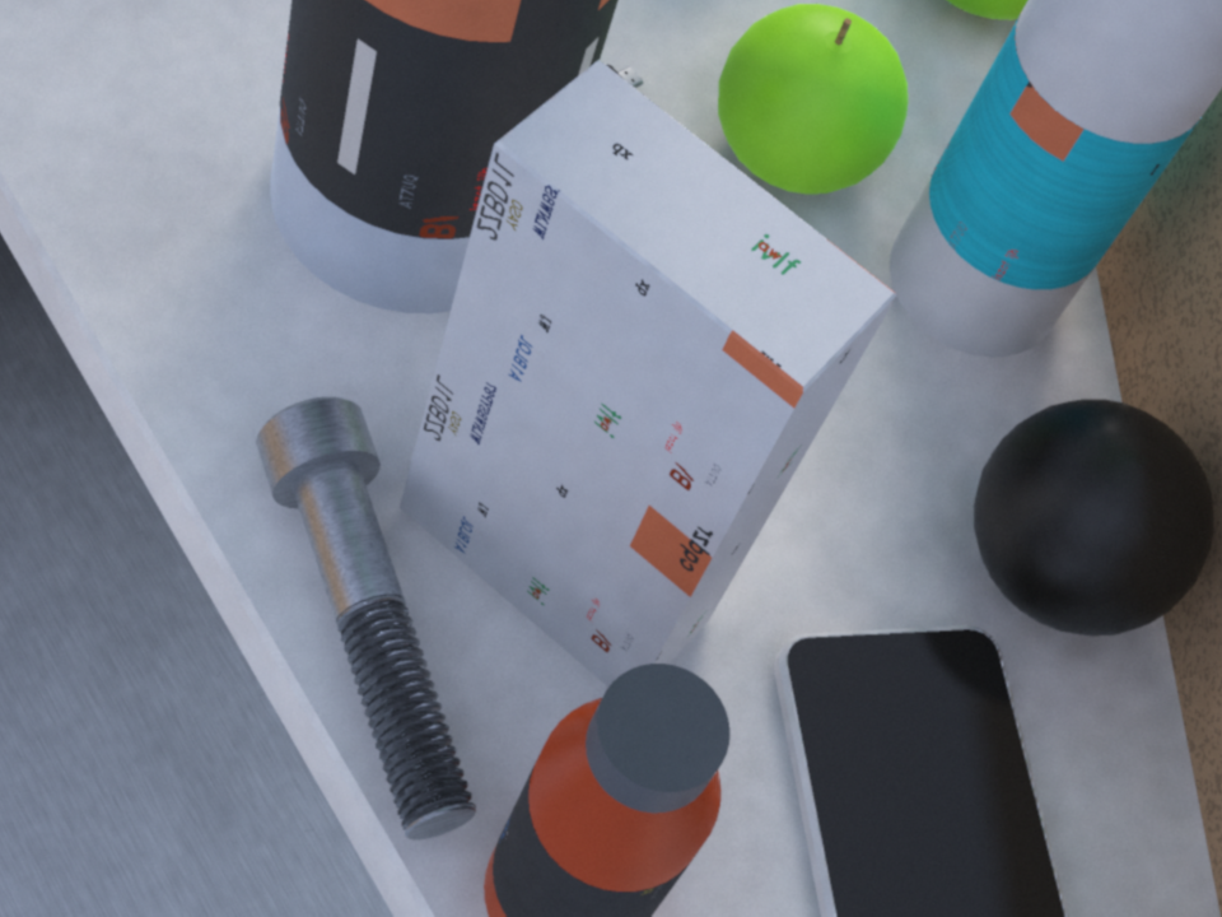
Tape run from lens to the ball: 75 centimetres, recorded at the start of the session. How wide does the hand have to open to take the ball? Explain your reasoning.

Distance from the camera ≈ 75.0 cm, as given
Endpoints: (974, 517), (1212, 517)
Size in the image = 1212 - 974 = 238 px
Focal length ≈ 2060 px
Physical size = distance from the camera · size in the image / focal length = 75.0 · 238 / 2060 = 8.7 cm
